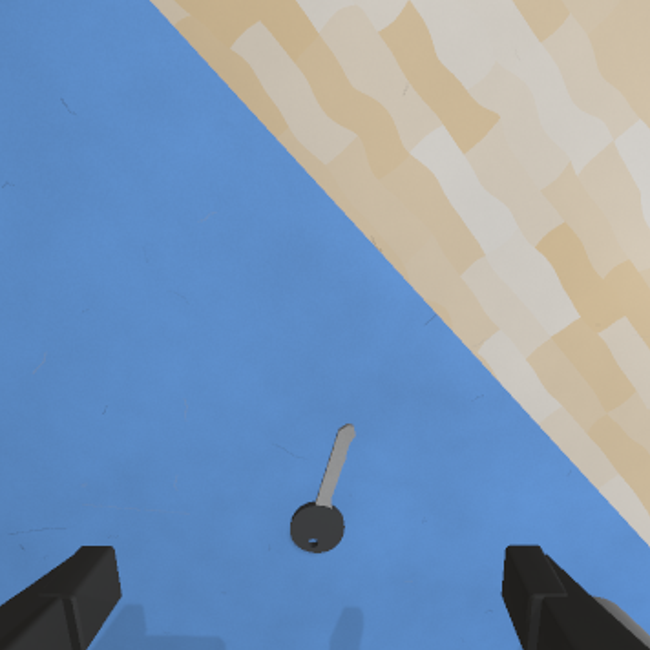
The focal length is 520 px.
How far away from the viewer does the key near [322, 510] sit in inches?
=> 7.4
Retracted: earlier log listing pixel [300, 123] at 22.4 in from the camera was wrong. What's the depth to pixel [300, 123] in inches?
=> 6.6
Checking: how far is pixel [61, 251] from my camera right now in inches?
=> 6.7
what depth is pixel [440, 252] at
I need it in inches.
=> 6.9
